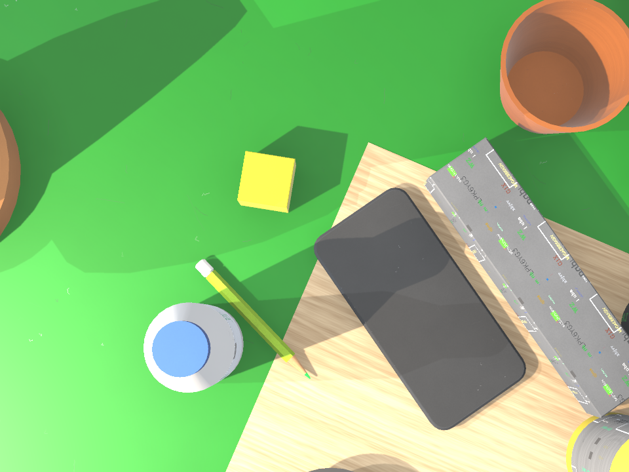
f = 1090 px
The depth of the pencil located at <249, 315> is 0.7 m.
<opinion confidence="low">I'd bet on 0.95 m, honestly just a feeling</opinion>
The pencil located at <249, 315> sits 0.7 m from the camera.
